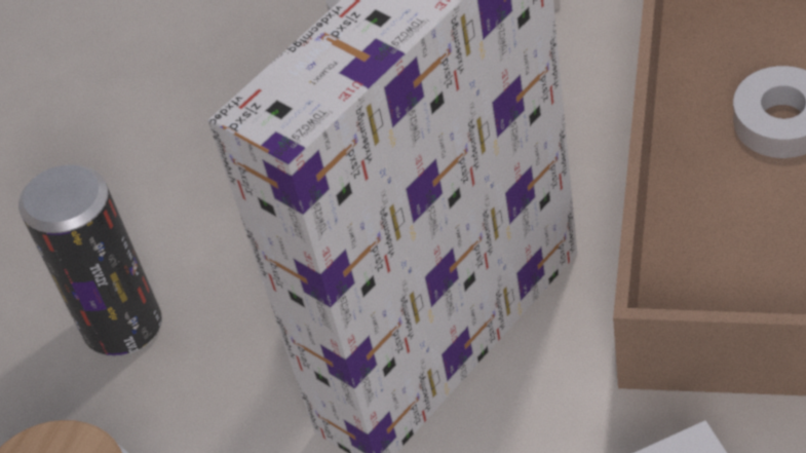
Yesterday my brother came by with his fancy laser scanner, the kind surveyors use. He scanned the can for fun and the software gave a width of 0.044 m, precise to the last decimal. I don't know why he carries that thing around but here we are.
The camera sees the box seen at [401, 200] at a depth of 0.805 m.
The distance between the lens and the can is 0.891 m.
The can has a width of 0.044 m.
